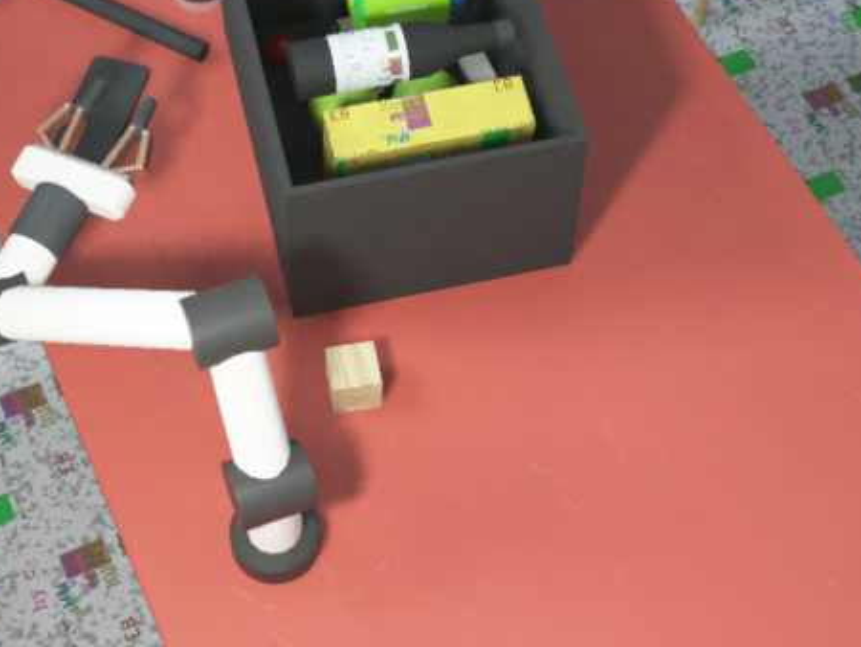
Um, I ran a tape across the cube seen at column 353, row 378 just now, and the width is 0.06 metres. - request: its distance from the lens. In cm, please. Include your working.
True span ≈ 6.0 cm (as stated)
Edges: (330, 381), (379, 373)
Span in pixels = √((379 - 330)² + (381 - 373)²) = 50 px
Focal length ≈ 1910 px
Depth = focal length × true span / span in pixels = 1910 × 6.0 / 50 = 229.2 cm
